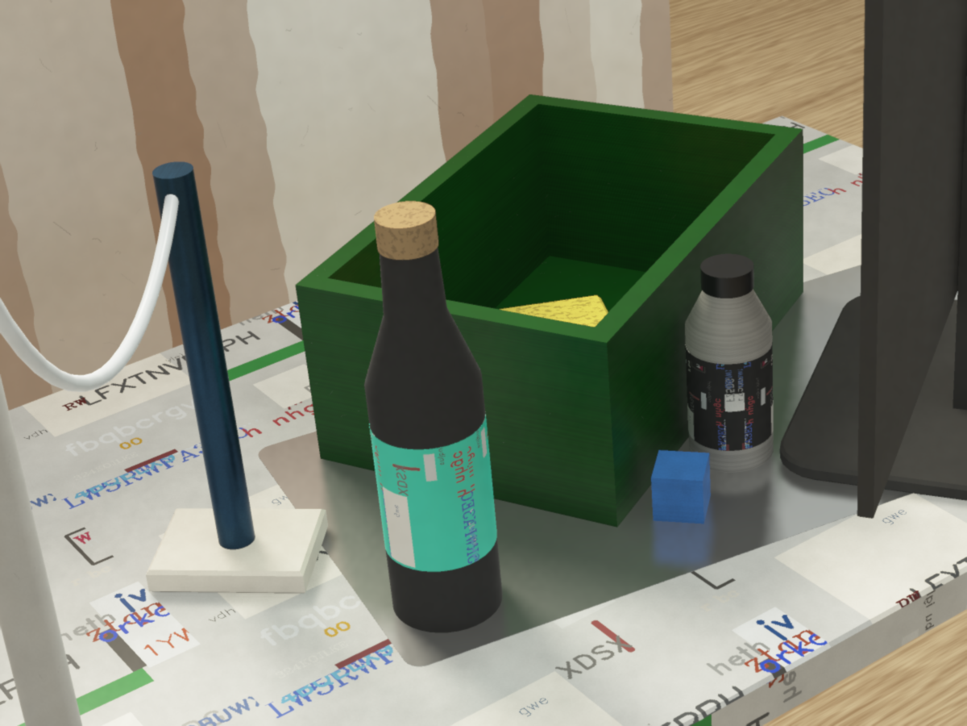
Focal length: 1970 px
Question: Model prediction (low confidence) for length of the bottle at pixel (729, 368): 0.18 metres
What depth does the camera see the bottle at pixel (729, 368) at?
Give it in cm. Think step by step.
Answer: True size ~ 13.0 cm
Edges: (727, 254), (730, 472)
Apparent size = sqrt((730 - 727)**2 + (472 - 254)**2) = 218 px
Depth = focal length * true size / apparent size = 1970 * 13.0 / 218 = 117.5 cm
